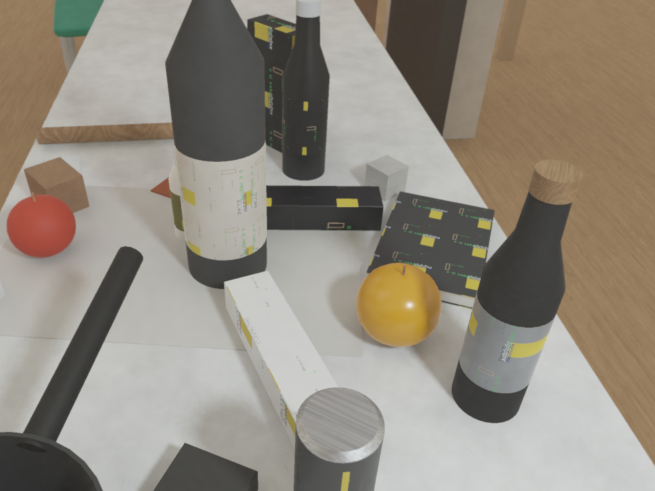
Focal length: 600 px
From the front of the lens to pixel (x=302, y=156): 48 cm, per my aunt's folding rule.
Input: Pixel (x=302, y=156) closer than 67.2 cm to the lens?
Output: Yes.
